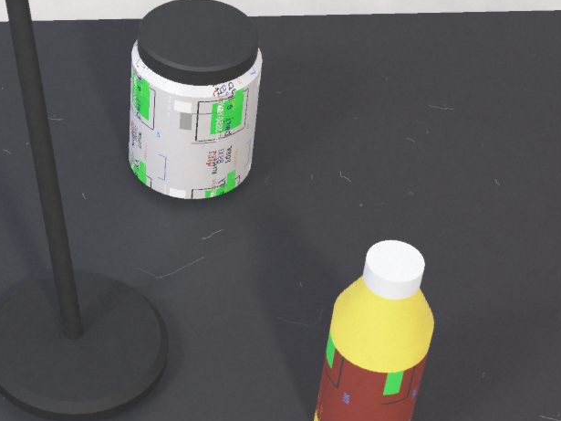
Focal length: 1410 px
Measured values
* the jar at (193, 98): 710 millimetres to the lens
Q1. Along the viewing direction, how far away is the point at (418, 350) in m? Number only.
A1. 0.599

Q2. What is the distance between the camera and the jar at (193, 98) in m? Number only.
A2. 0.71

